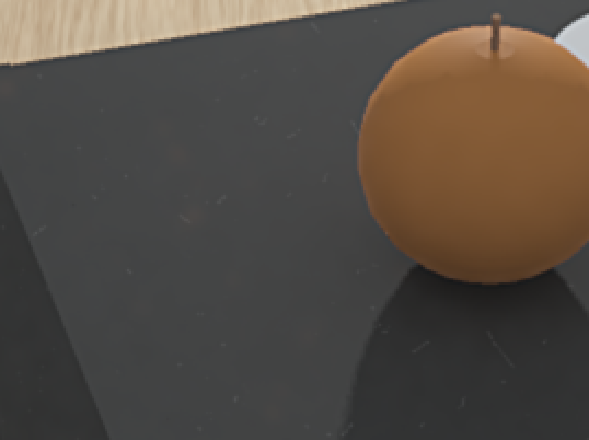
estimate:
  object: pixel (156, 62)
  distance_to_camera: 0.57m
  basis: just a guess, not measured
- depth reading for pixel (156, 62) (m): 0.78
